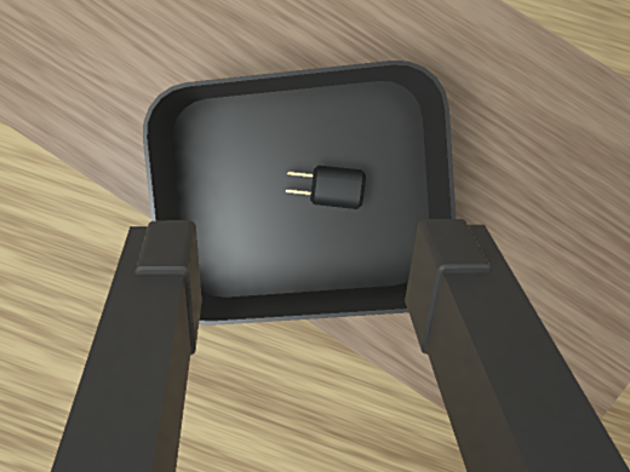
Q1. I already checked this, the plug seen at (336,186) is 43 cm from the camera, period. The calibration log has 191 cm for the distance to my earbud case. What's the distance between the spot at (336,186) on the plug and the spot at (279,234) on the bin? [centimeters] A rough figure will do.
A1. Approximately 6 cm.

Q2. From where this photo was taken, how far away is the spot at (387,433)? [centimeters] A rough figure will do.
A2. Approximately 48 cm.

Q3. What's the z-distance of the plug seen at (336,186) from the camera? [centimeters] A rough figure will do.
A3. 43 cm.

